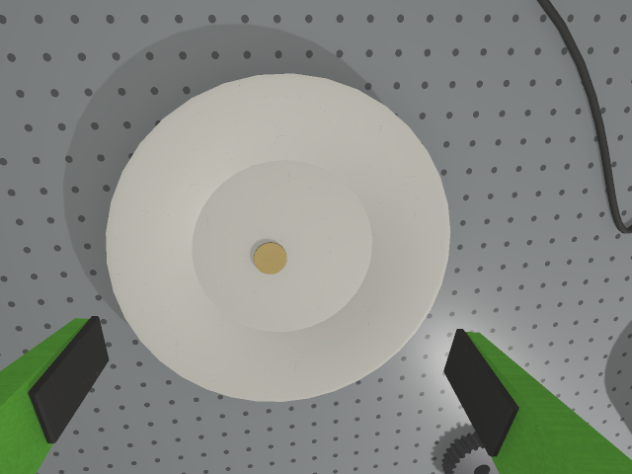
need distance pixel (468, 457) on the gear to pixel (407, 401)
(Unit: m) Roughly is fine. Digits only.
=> 0.06
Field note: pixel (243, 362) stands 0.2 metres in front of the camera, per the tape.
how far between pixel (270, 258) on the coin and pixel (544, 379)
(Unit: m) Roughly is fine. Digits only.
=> 0.23
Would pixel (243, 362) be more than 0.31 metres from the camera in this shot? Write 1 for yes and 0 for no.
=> 0
